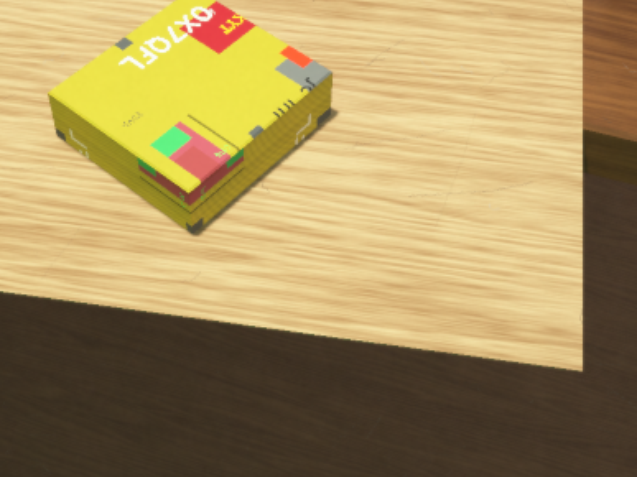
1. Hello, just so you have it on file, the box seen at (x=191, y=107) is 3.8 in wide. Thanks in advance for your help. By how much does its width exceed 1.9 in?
1.9 in
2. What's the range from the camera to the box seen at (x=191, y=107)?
about 20.1 in
